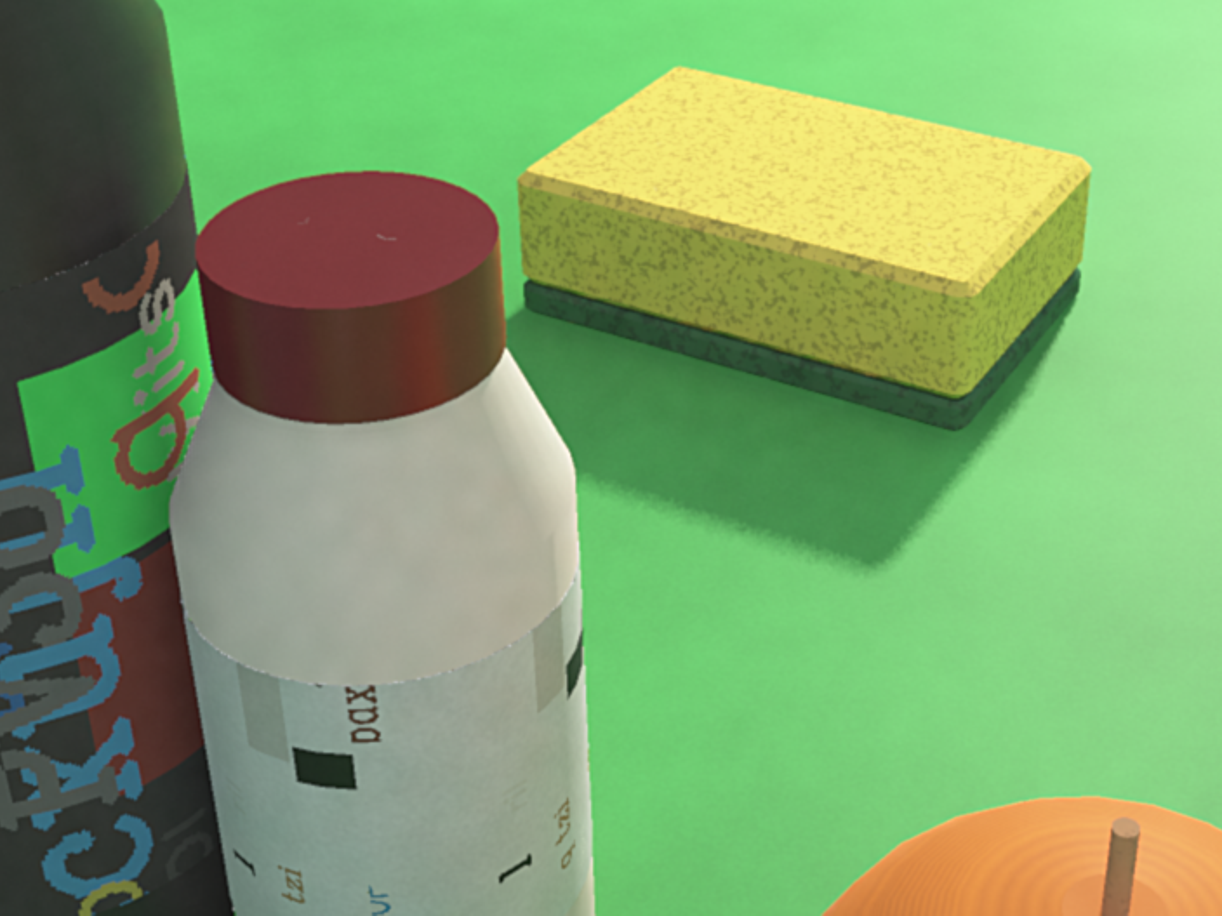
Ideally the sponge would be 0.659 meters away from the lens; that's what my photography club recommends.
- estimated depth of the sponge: 0.364 meters
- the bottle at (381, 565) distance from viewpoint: 0.21 meters
